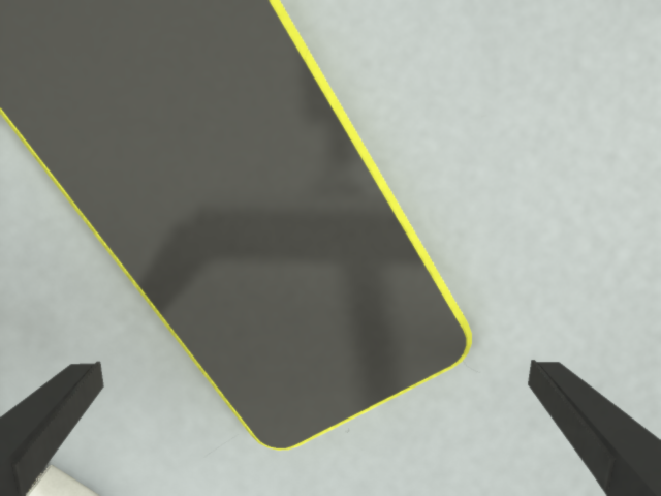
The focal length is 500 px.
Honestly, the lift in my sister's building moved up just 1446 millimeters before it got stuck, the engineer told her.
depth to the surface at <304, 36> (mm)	122
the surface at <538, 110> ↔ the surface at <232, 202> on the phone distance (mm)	80
